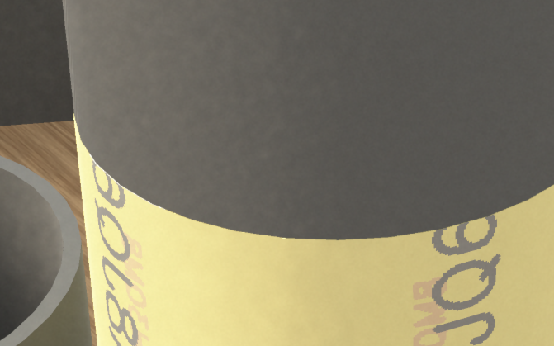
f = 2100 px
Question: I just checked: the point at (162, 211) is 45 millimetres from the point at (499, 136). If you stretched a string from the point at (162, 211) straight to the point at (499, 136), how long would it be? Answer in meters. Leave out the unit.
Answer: 0.045

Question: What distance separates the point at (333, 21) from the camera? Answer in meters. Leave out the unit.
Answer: 0.249

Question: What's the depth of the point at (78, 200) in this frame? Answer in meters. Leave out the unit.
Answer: 0.554

